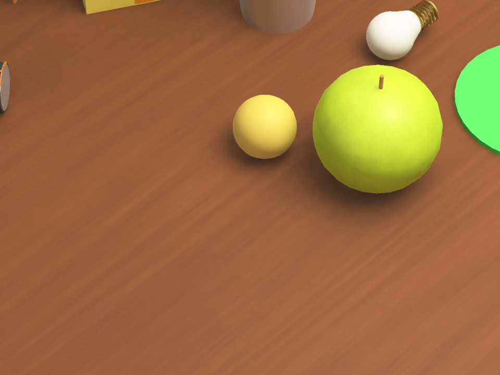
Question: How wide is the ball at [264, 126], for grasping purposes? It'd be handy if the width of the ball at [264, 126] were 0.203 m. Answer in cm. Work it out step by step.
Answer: Depth ≈ 101.7 cm
Opposite edges: (233, 126), (296, 126)
Size in the image = 296 − 233 = 63 px
Focal length ≈ 1660 px
Actual size = depth × size in the image / focal length = 101.7 × 63 / 1660 = 3.9 cm
